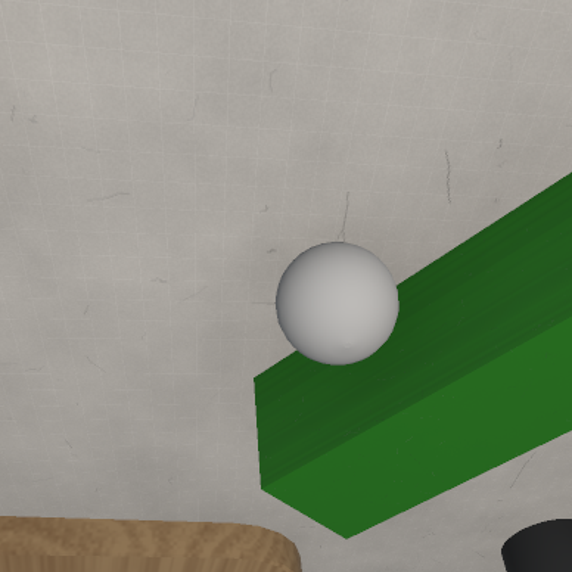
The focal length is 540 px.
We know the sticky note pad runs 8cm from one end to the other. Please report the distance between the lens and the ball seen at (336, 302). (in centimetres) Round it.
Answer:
16
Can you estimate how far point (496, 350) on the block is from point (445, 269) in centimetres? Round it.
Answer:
4
